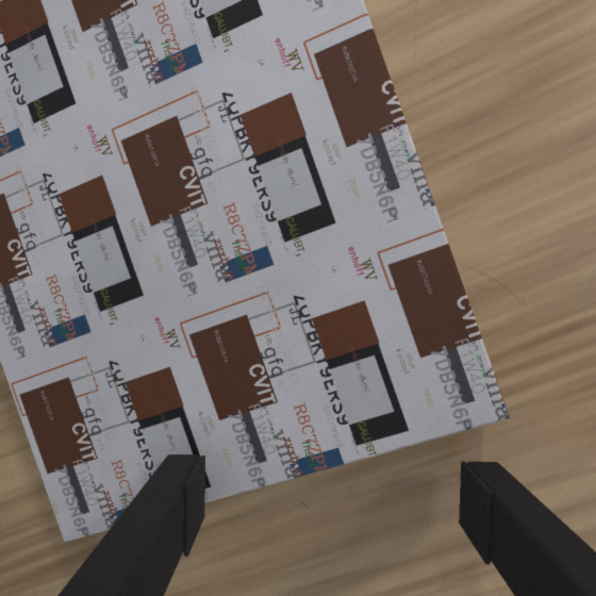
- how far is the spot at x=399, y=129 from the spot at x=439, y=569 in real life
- about 14.5 centimeters
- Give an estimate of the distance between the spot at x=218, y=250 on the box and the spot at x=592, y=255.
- about 11.7 centimeters
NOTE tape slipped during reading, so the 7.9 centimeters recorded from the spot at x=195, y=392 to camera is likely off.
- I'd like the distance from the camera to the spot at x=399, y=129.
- about 11.4 centimeters
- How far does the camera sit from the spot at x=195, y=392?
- about 12.7 centimeters
